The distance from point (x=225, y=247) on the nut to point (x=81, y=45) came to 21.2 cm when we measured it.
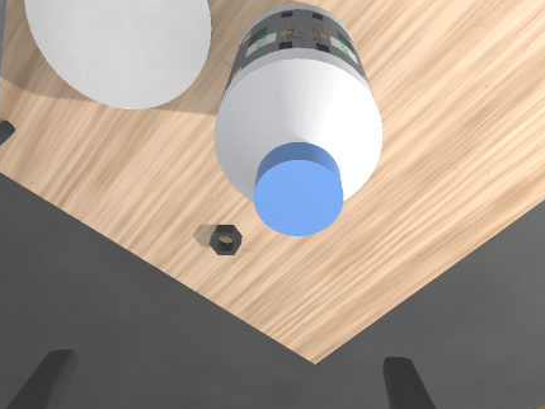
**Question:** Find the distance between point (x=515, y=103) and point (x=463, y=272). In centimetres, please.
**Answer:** 17.5 cm

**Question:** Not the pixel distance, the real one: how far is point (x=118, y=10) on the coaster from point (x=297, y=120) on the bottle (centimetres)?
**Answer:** 20.3 cm

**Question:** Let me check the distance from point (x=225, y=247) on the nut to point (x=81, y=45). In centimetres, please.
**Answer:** 21.2 cm

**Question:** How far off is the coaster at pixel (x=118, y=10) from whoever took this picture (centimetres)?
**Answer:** Depth: 36.9 cm.

